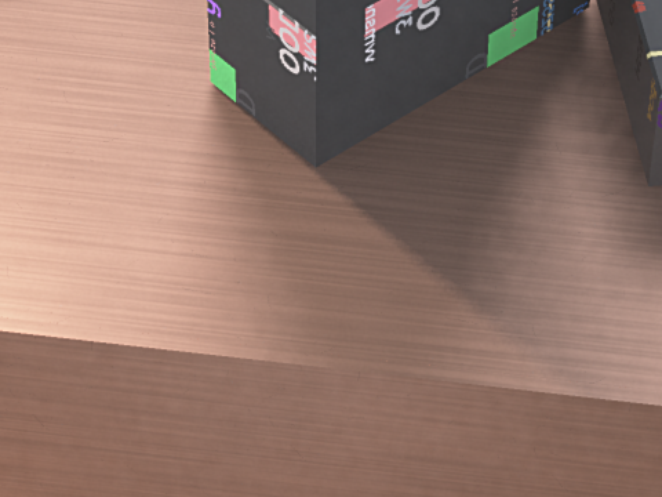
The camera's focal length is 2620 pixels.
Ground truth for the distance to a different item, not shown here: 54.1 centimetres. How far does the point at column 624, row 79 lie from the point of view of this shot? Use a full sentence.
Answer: The depth at the point at column 624, row 79 is 62.4 centimetres.
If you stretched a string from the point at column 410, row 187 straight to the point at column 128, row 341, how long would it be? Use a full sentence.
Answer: Going straight from the point at column 410, row 187 to the point at column 128, row 341 covers 7.9 centimetres.
